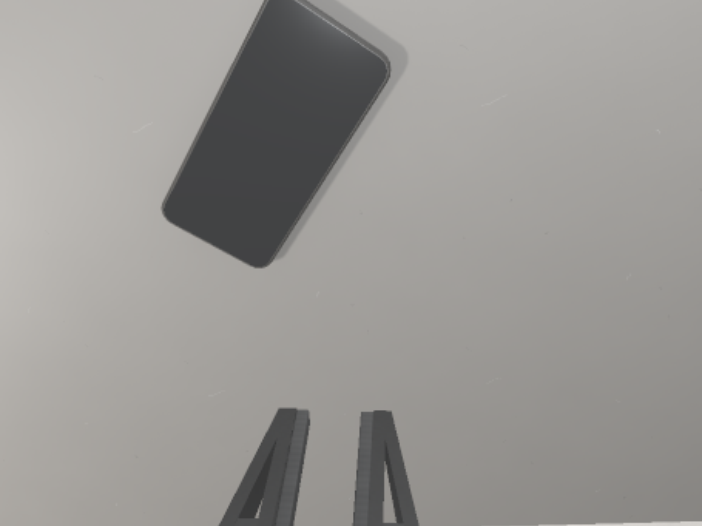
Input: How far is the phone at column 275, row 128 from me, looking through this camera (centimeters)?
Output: 37 centimetres
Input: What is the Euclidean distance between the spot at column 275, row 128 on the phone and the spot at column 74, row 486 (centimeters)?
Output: 37 centimetres
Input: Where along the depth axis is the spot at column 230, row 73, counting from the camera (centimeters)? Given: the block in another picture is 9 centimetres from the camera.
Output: 35 centimetres
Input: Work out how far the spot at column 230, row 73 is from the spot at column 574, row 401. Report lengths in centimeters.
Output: 32 centimetres
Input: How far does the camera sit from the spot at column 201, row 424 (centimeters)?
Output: 50 centimetres
